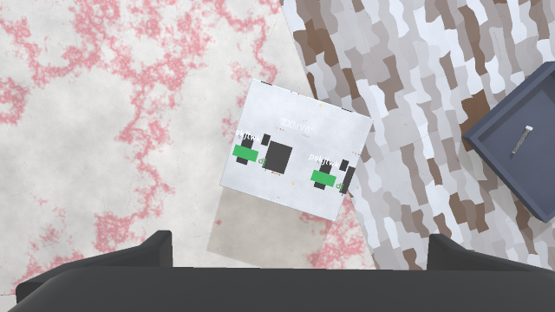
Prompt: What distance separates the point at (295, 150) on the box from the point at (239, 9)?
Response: 0.165 m

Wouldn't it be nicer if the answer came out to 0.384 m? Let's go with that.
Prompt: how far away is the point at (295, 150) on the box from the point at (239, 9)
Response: 0.165 m

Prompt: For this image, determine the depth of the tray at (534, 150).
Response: 0.395 m

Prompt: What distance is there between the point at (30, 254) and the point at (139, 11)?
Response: 0.323 m

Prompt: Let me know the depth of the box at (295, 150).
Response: 0.345 m

